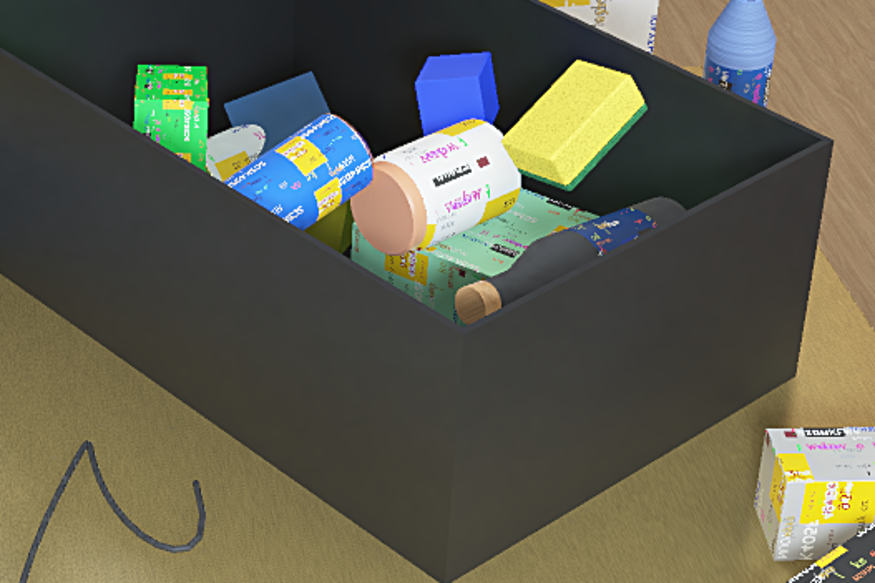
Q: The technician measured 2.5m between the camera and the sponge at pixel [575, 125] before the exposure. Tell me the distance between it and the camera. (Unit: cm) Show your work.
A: Distance = 250.0 cm (from the question)
Answer: 250.0 cm
